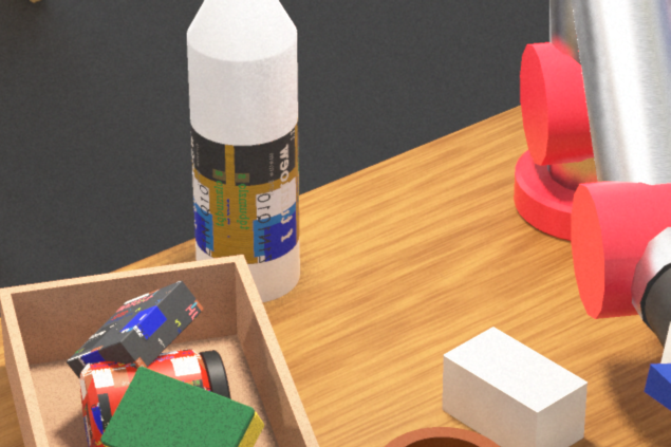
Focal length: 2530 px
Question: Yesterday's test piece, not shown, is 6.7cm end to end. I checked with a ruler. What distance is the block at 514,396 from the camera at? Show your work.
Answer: Actual span: about 12.5 cm
Endpoints: (444, 355), (583, 438)
Apparent span = sqrt((583 - 444)^2 + (438 - 355)^2) = 162 px
Distance = focal length * actual span / apparent span = 2530 * 12.5 / 162 = 195.2 cm
